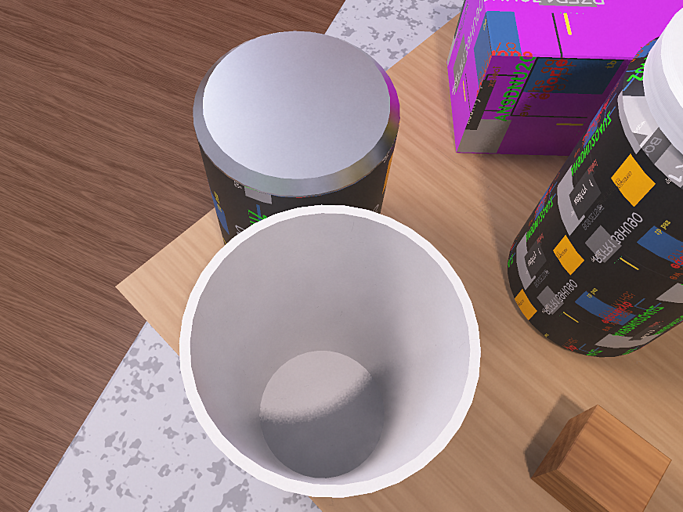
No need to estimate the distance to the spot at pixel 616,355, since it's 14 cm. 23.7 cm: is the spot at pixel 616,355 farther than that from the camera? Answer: no
